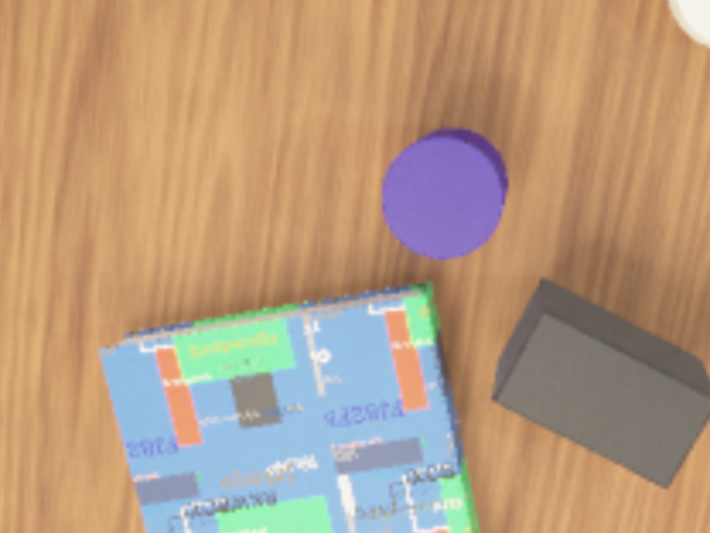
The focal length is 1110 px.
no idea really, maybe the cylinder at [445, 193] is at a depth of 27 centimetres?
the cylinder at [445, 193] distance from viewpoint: 36 centimetres
